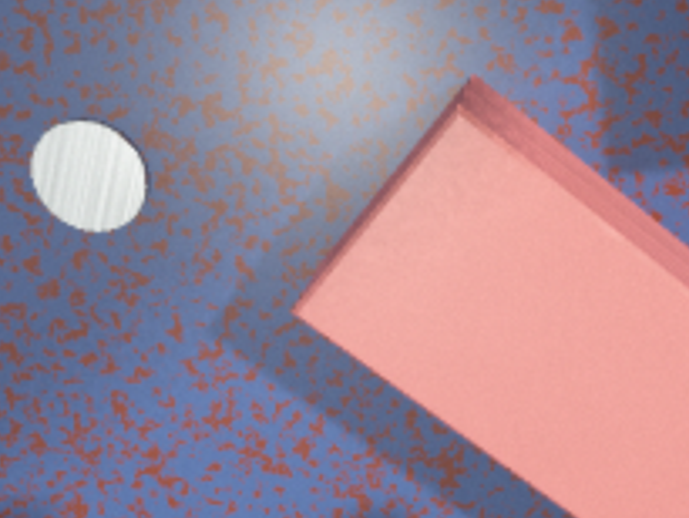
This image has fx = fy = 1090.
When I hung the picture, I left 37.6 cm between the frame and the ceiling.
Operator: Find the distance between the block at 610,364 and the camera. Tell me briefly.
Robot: The depth is 18.5 cm.
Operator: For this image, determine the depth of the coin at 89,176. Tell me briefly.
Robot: 21.9 cm, roughly.
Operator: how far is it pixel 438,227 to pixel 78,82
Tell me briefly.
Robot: Roughly 7.7 cm in a straight line.
